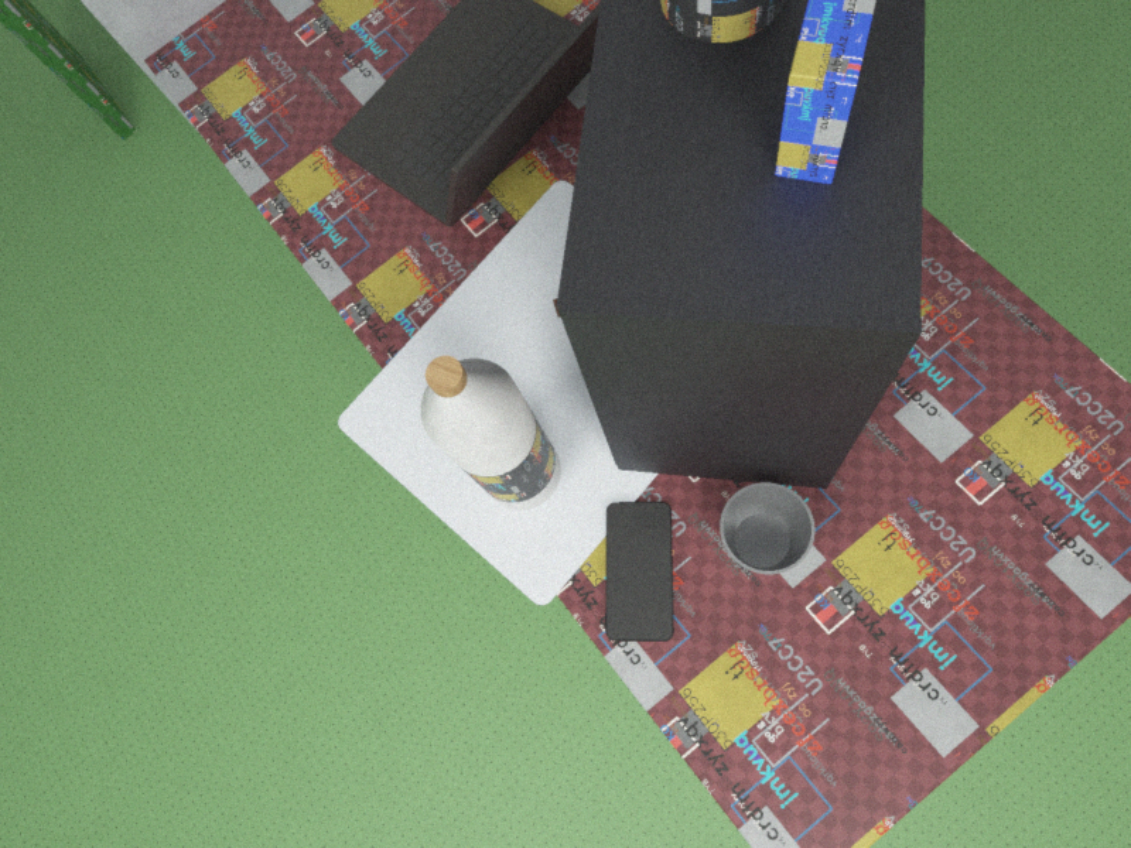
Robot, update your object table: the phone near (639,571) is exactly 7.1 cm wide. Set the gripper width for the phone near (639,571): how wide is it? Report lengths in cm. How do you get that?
Physical size ≈ 7.1 cm (your figure)
No estimate is needed, so the answer is 7.1 cm.
